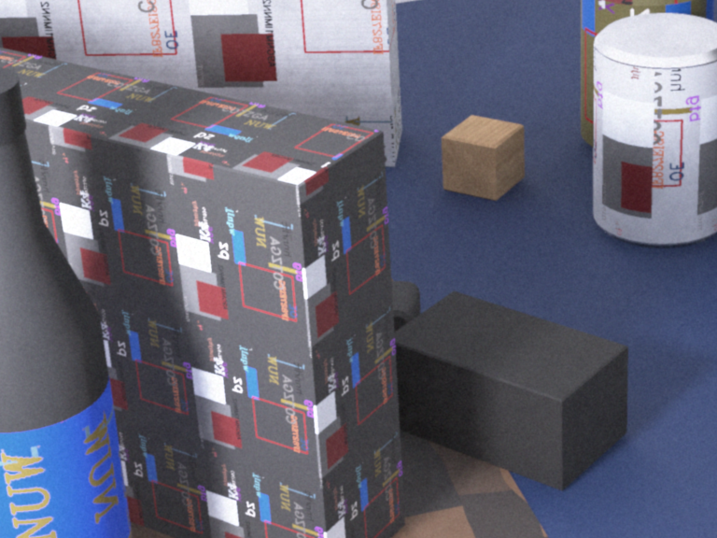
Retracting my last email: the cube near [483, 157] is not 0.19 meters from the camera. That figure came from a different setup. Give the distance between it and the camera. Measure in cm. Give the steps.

True span ≈ 4.8 cm
Opposite edges: (442, 157), (524, 157)
Span in the image = 524 - 442 = 82 px
Focal length ≈ 1770 px
Distance from the camera = focal length · true span / span in the image = 1770 · 4.8 / 82 = 103.6 cm
